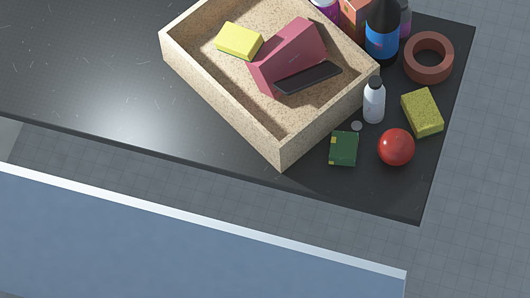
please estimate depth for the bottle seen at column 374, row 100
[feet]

10.4 feet

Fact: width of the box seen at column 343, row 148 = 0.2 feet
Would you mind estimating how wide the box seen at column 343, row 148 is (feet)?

0.2 feet

